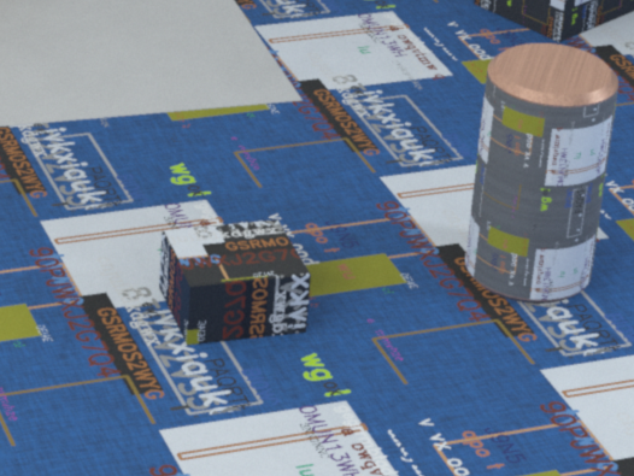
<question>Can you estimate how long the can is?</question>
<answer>0.13 m</answer>
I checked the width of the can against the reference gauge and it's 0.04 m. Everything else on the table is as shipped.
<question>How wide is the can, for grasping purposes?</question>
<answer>0.04 m</answer>
